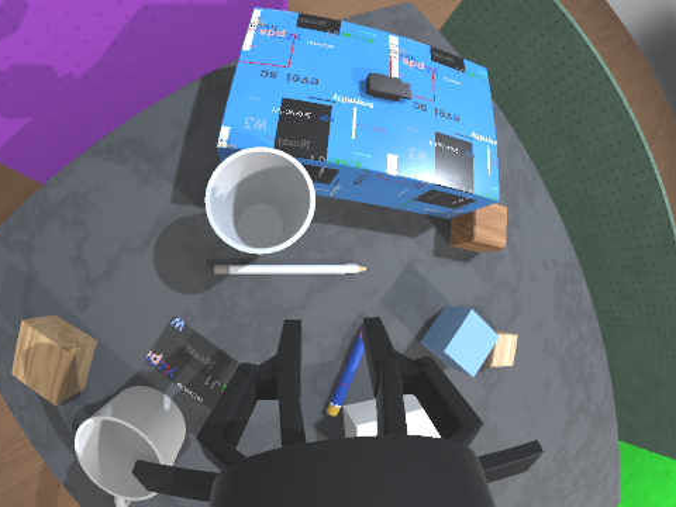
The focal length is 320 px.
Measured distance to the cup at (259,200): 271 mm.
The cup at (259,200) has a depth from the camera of 271 mm.
